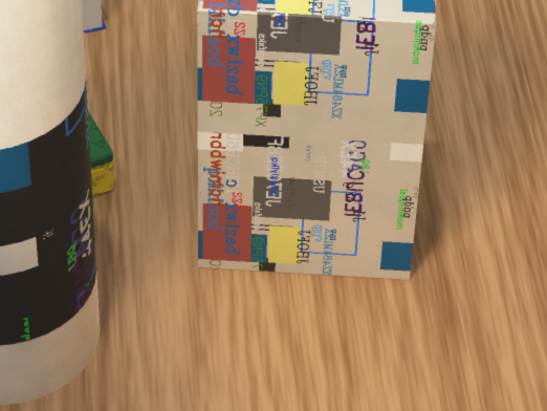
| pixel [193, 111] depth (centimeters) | 103.7 |
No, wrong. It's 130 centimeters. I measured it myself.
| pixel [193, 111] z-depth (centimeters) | 130 |
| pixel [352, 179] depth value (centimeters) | 114 |
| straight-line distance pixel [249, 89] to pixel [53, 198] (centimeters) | 13.6 |
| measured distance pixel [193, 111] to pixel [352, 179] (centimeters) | 19.4 |
